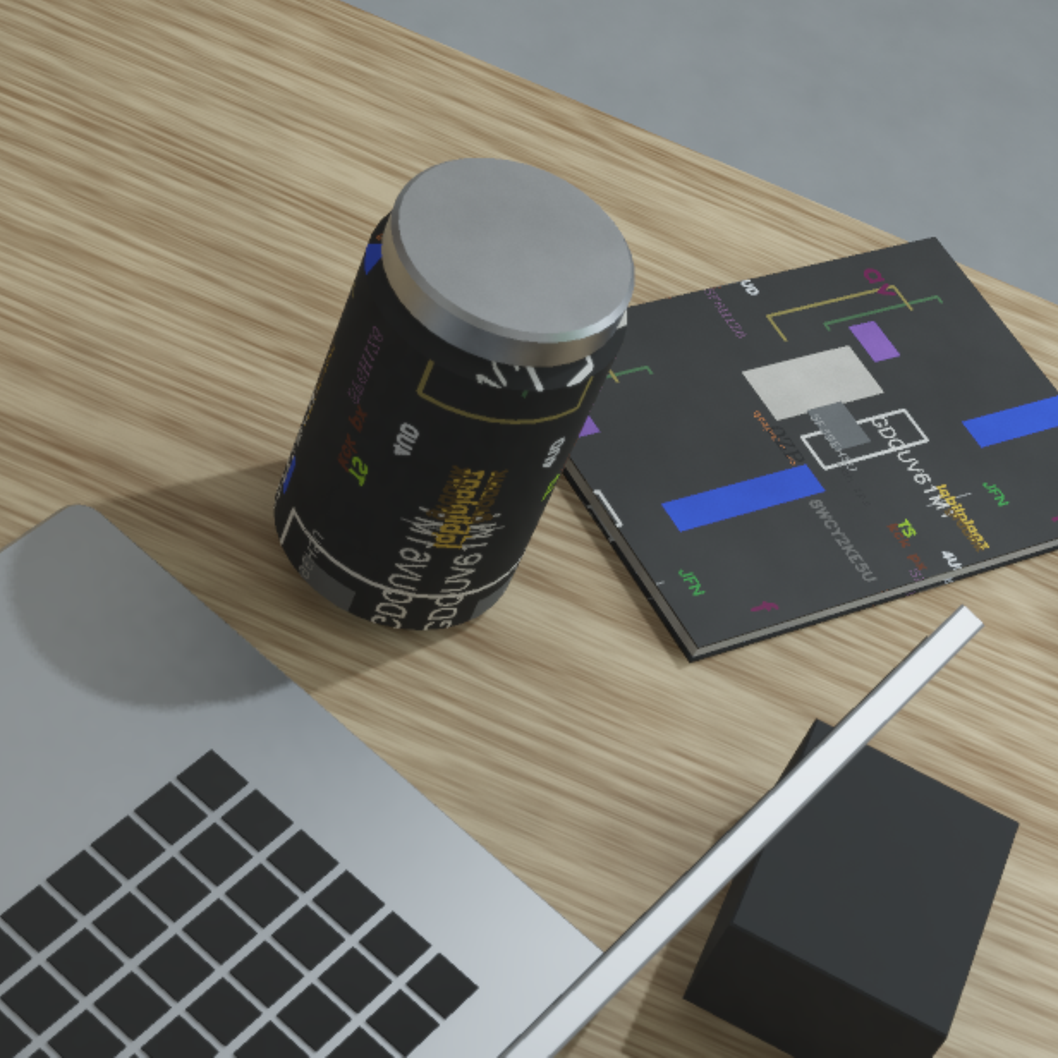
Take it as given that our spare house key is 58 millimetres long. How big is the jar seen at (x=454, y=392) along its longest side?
160 millimetres

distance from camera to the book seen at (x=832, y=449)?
1111 millimetres

